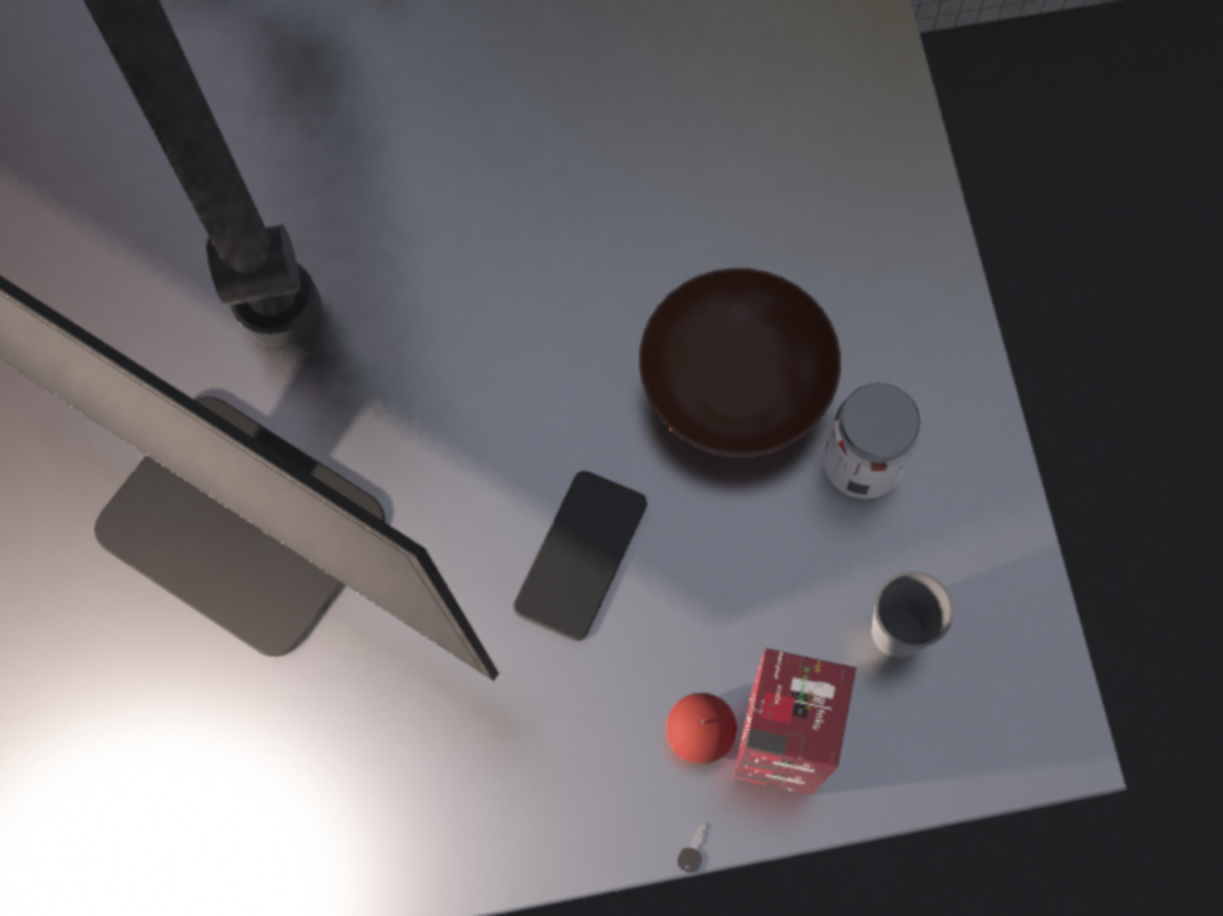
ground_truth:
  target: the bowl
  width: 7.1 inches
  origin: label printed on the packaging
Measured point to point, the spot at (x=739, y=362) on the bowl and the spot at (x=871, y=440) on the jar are 7.4 inches apart.
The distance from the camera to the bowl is 51.6 inches.
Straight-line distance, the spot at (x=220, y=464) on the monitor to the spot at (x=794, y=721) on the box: 17.3 inches.
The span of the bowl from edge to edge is 7.1 inches.
